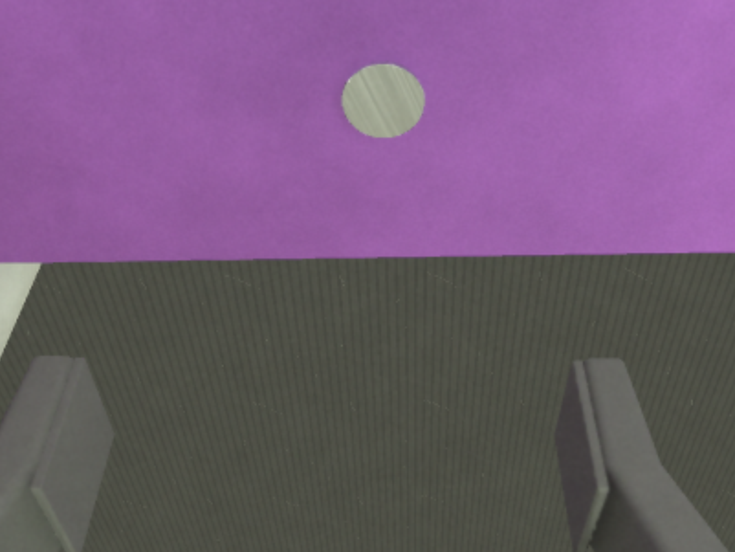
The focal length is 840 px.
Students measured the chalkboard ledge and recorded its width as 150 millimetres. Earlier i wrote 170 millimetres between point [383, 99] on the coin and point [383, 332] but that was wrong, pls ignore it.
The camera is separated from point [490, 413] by 1452 millimetres.
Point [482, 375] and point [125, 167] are 1211 millimetres apart.
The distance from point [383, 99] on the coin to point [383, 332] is 1130 millimetres.
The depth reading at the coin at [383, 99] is 198 millimetres.
